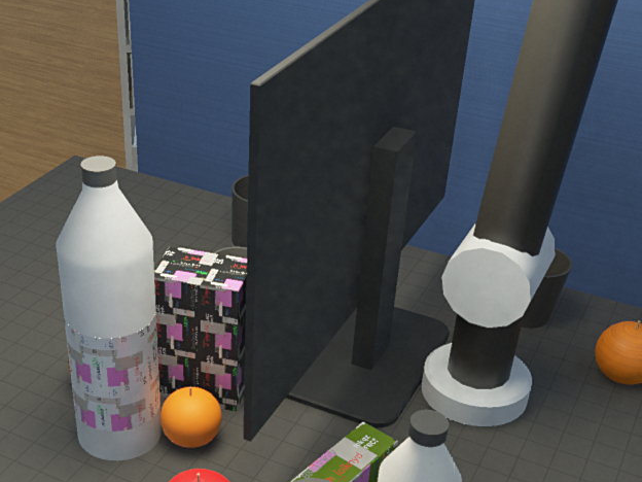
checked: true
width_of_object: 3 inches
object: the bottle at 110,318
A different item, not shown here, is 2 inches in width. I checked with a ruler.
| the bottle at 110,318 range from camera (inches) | 32 |
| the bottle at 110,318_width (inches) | 3 |
